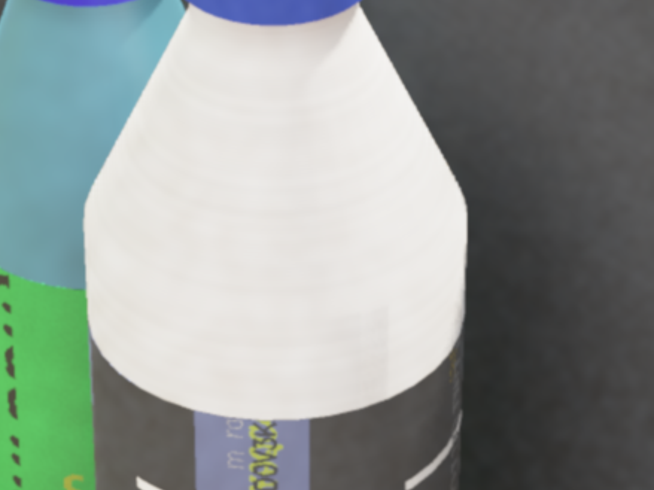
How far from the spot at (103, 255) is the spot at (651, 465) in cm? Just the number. 10.4
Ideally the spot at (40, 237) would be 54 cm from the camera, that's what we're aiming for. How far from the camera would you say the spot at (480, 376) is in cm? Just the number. 60.7
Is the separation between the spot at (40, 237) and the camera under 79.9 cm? Yes
